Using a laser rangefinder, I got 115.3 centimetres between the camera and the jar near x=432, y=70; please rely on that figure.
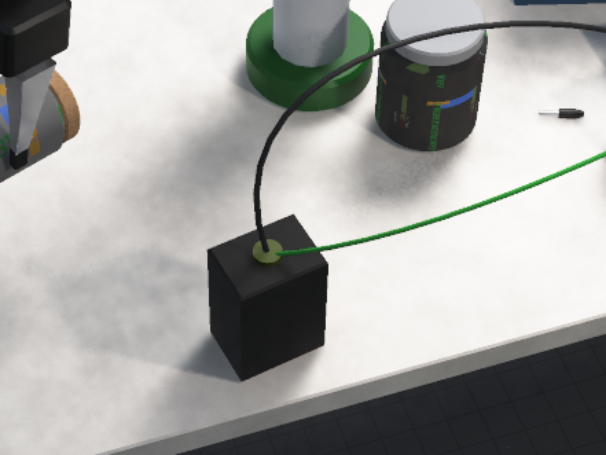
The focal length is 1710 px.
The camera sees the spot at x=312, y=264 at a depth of 104.2 centimetres.
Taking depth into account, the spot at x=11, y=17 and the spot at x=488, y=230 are 39.6 centimetres apart.
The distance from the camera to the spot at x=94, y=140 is 122.1 centimetres.
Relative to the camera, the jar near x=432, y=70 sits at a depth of 115.3 centimetres.
